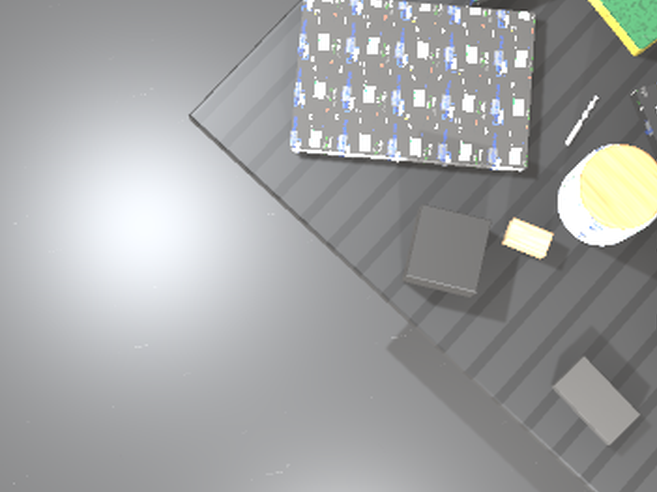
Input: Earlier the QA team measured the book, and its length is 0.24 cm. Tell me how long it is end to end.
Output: Roughly 0.24 m. The 0.24 cm figure must have the wrong number or unit.
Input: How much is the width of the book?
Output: about 0.17 m
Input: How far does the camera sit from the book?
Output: about 1.62 m
